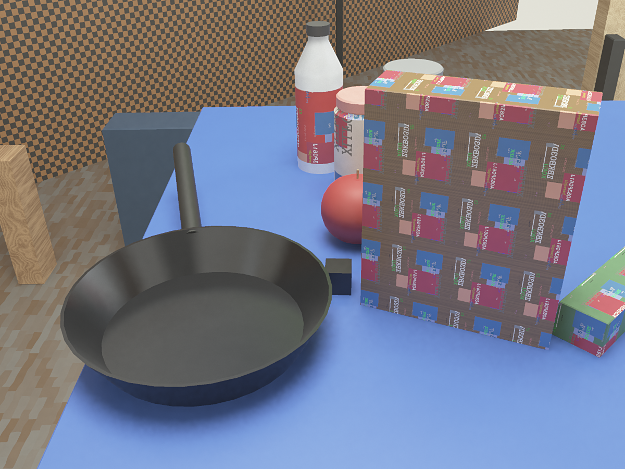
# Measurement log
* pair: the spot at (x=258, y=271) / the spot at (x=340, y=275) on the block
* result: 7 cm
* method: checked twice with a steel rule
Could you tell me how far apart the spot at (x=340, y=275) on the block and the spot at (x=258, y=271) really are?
7 cm
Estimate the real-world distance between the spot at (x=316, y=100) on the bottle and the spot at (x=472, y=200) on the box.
27.8 cm
